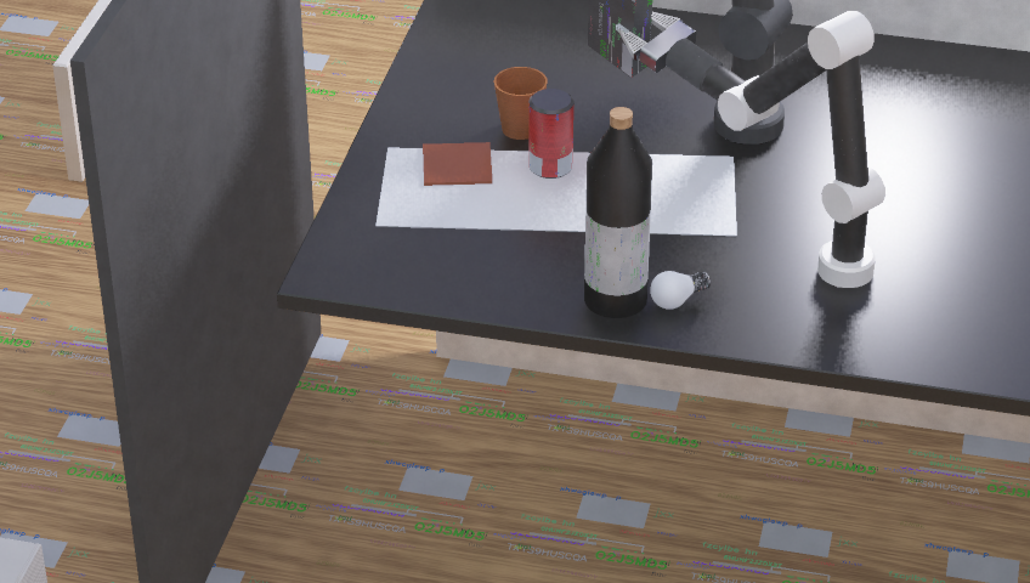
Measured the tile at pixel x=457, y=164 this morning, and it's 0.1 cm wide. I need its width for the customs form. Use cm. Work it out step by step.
0.1 cm can't be right, so I'll go by the picture.
Depth ≈ 367.6 cm
Edge pixels: (424, 164), (491, 163)
Span in pixels = √((491 − 424)² + (164 − 163)²) = 67 px
Focal length ≈ 2450 px
Physical span = depth × span in pixels ÷ focal length = 367.6 × 67 ÷ 2450 = 10.1 cm
